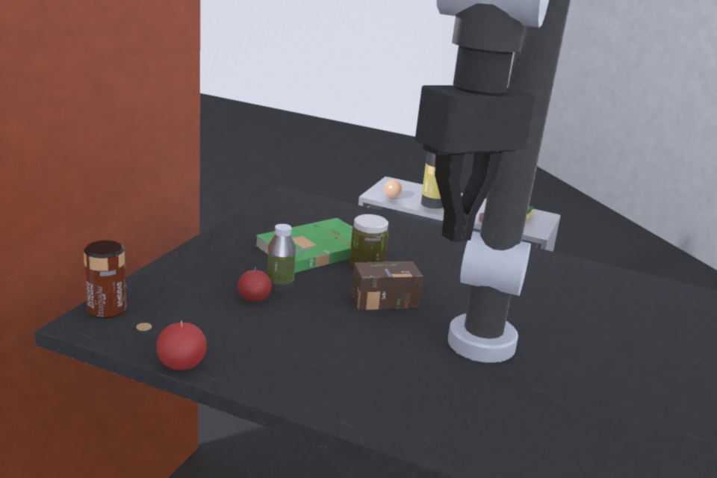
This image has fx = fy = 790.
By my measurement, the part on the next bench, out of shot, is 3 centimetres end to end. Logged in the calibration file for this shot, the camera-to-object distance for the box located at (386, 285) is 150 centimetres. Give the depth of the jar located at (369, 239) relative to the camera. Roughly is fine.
162 centimetres
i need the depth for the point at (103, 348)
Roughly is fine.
131 centimetres
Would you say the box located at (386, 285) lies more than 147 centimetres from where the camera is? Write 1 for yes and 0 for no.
1
